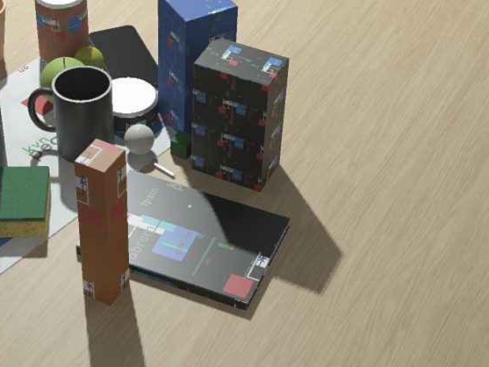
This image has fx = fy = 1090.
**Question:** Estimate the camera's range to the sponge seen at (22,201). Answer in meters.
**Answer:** 1.3

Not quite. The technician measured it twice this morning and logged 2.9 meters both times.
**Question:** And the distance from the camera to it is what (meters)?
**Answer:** 2.9

